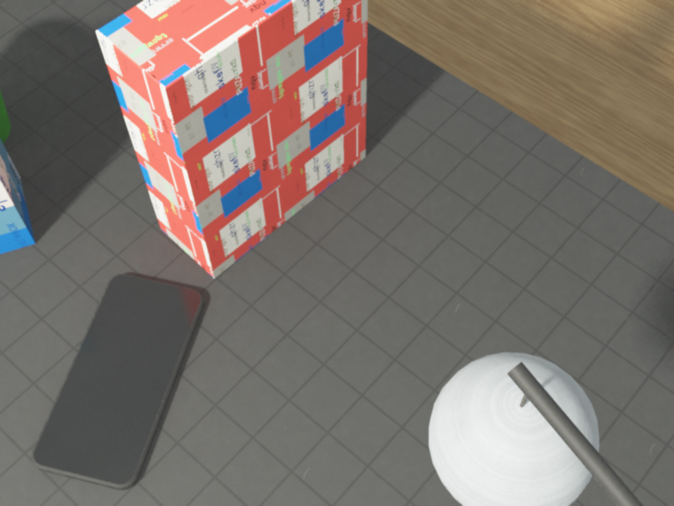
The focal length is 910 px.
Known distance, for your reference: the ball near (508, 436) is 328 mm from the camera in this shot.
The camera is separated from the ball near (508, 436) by 328 mm.
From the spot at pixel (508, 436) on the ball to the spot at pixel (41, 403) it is 409 mm.
